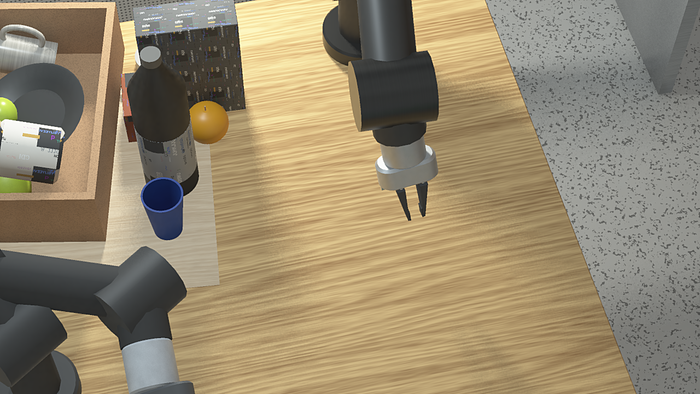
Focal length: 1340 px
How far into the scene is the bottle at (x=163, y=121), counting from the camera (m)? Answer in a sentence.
Along the camera's viewing axis, the bottle at (x=163, y=121) is 2 meters out.
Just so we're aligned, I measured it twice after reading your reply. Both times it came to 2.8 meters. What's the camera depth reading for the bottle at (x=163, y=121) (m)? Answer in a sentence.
The z-distance from the camera to the bottle at (x=163, y=121) is 2.8 meters.
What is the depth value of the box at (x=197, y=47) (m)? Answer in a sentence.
The range from the camera to the box at (x=197, y=47) is 2.97 meters.
